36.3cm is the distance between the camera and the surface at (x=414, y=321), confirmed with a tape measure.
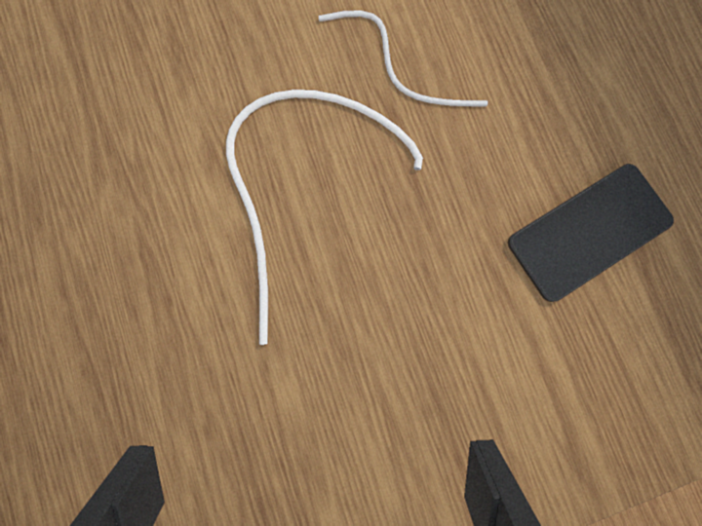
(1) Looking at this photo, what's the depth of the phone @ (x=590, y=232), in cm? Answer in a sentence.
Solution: The range from the camera to the phone @ (x=590, y=232) is 37.2cm.
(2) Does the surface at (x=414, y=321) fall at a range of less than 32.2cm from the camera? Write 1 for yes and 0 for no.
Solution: 0
